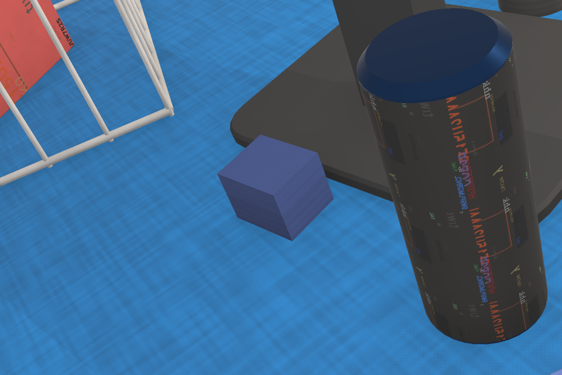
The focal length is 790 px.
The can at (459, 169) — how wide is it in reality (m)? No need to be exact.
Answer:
Approx. 0.05 m
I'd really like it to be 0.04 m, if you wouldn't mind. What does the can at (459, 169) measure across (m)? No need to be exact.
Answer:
Approx. 0.05 m
